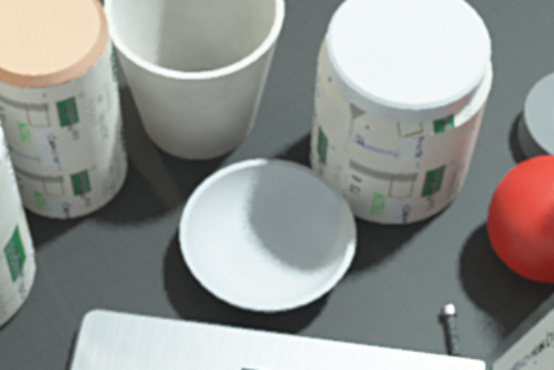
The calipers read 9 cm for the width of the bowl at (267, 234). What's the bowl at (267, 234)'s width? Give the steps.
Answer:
True size ≈ 9.0 cm (as stated)
There's nothing to calculate: the width is 9.0 cm.
